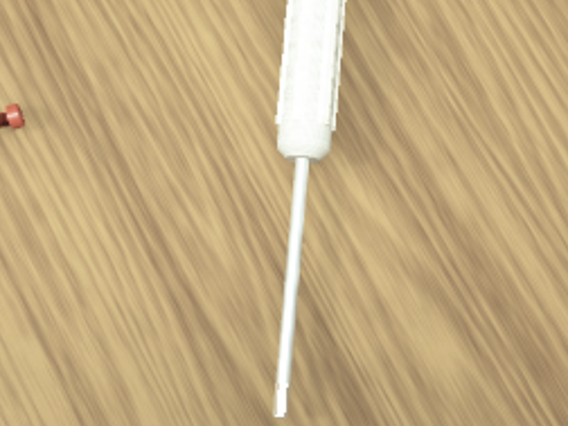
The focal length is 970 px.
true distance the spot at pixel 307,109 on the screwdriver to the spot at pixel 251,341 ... 73 millimeters
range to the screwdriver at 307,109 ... 295 millimeters
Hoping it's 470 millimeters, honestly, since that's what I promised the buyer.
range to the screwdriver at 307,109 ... 295 millimeters
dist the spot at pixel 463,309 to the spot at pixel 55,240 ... 129 millimeters
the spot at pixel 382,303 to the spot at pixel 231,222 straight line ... 54 millimeters
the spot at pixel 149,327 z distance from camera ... 298 millimeters
